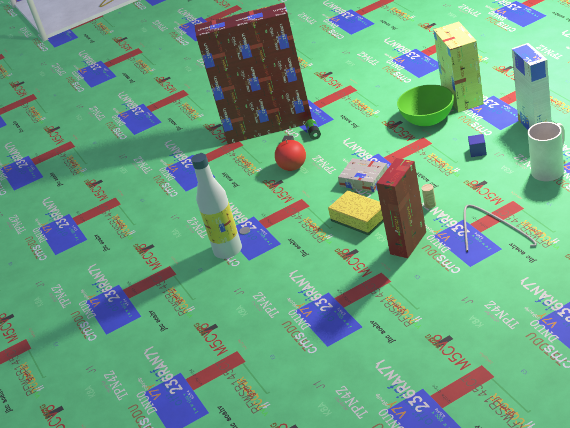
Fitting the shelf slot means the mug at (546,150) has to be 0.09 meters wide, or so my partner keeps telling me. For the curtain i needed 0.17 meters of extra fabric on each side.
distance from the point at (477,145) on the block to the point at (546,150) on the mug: 0.18 meters.
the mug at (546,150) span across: 0.06 meters.
